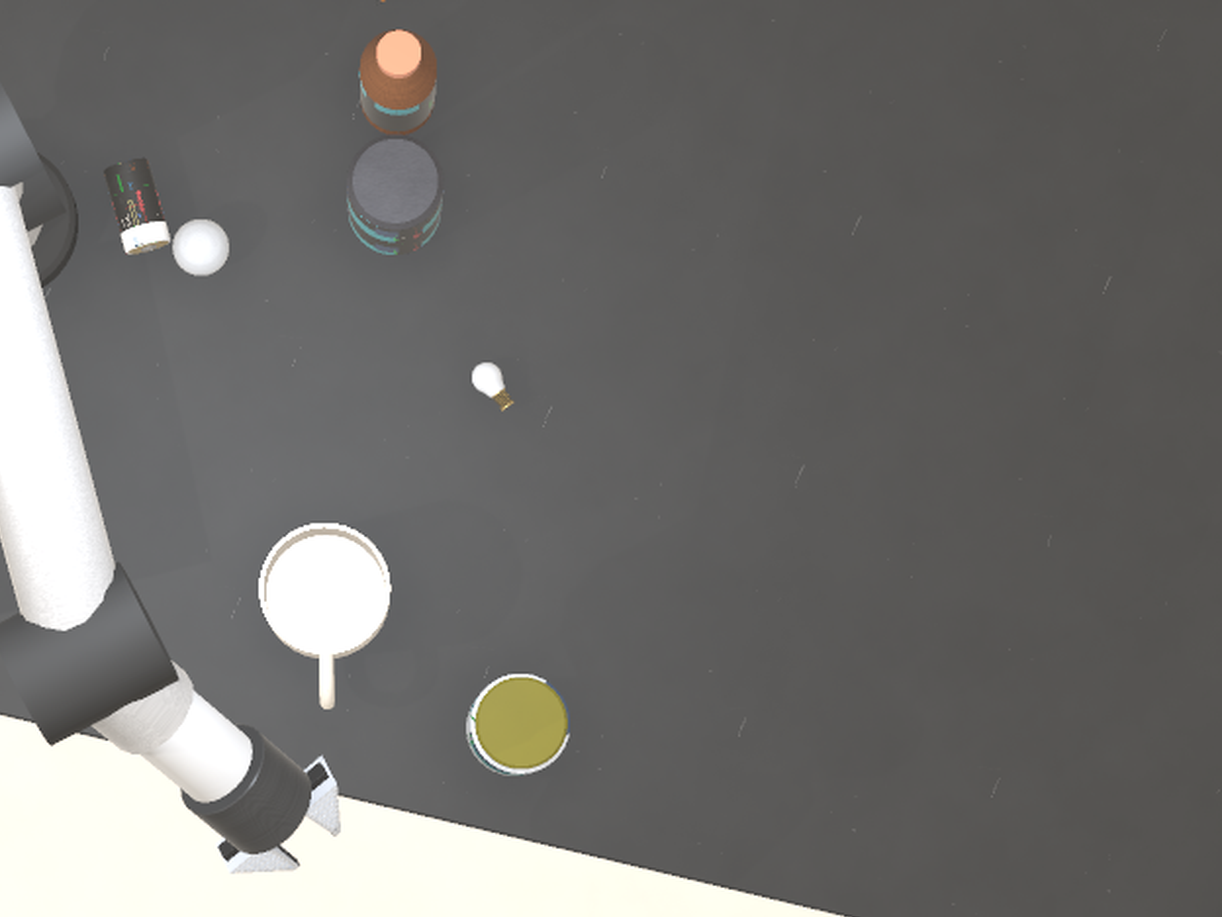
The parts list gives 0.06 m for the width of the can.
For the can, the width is 0.06 m.
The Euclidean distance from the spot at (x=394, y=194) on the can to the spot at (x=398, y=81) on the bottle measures 0.07 m.
